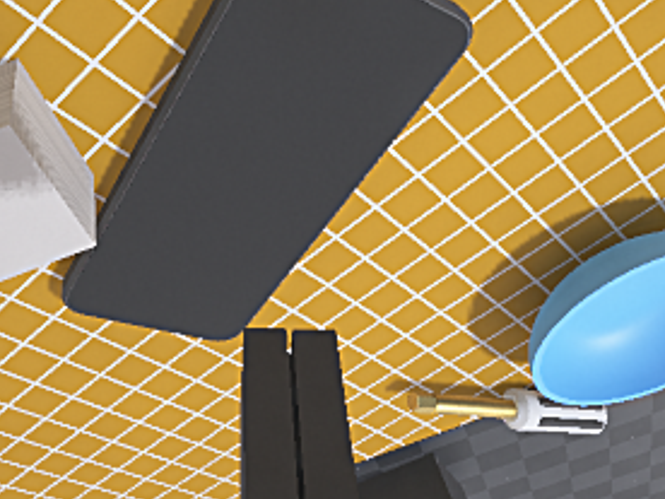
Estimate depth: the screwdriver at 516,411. 339mm.
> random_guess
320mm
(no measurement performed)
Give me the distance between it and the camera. 339mm.
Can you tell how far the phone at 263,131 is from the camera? 192mm.
